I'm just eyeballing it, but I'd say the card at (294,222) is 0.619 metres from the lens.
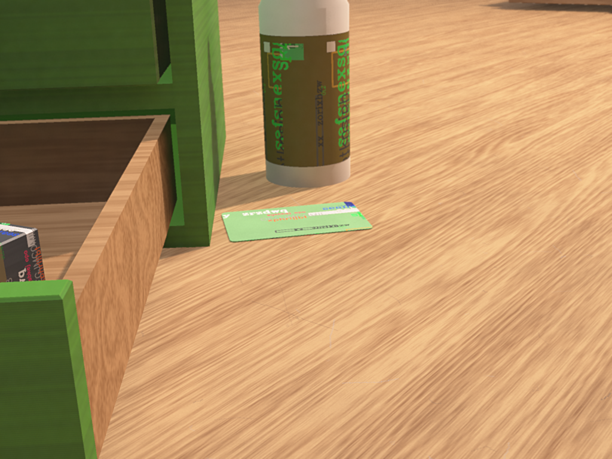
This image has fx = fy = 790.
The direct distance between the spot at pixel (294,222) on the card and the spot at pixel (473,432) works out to 0.233 metres.
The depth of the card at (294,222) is 0.486 metres.
